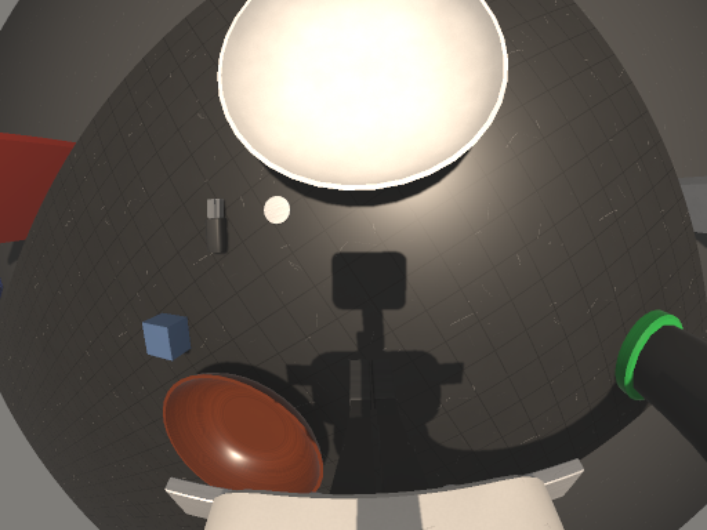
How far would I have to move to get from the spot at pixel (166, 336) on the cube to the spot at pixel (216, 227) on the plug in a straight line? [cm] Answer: 10.2
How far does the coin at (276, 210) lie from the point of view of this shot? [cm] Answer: 22.6
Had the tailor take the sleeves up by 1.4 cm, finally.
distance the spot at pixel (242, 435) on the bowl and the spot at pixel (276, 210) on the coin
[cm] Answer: 21.7
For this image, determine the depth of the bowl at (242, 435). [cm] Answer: 26.3
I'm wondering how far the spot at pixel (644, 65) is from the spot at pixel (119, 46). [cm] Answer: 255.8
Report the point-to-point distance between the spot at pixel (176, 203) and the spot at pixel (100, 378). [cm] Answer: 26.7
